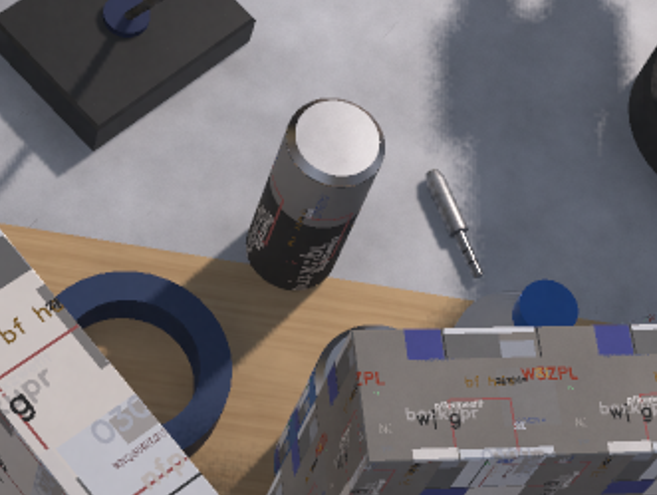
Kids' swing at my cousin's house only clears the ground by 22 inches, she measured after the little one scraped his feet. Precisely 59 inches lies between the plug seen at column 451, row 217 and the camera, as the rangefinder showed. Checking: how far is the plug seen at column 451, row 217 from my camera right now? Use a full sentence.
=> The scene depth at the plug seen at column 451, row 217 is 59 inches.
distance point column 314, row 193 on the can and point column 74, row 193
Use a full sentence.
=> Going straight from point column 314, row 193 on the can to point column 74, row 193 covers 8.1 inches.
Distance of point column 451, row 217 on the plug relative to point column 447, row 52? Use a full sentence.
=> A string stretched from point column 451, row 217 on the plug to point column 447, row 52 would measure 5.8 inches.
